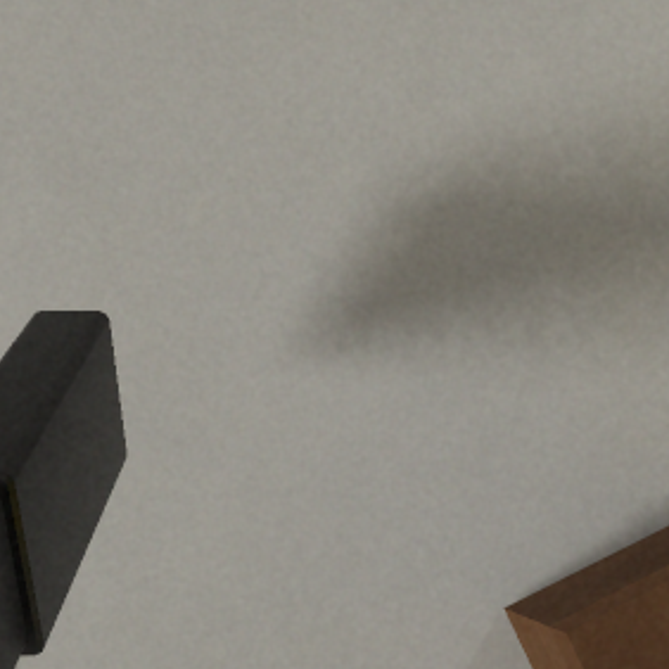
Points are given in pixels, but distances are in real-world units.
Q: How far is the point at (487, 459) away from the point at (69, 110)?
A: Around 8 cm
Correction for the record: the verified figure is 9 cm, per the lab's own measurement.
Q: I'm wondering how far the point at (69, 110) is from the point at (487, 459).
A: 9 cm
